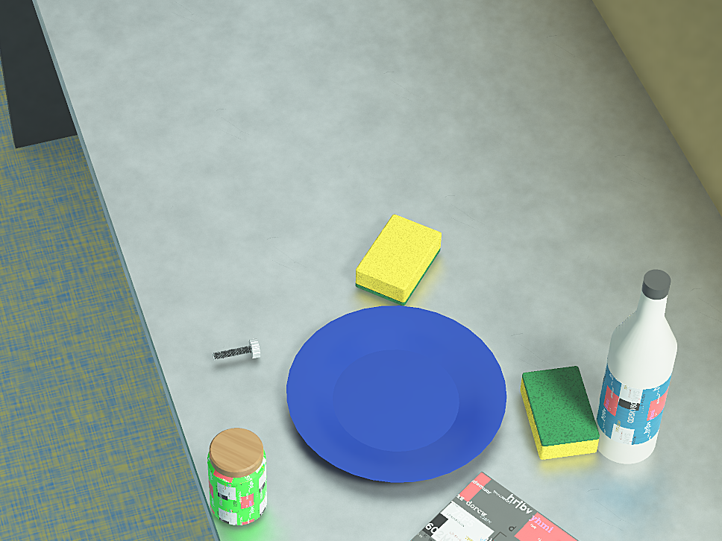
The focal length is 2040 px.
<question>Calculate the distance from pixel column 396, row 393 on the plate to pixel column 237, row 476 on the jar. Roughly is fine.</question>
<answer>Close to 1 ft.</answer>
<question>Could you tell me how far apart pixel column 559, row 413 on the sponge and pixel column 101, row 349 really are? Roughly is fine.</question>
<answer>Roughly 4 ft.</answer>
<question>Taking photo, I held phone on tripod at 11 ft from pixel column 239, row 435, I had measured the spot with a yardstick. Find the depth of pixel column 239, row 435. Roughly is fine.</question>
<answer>The depth is 11 ft.</answer>
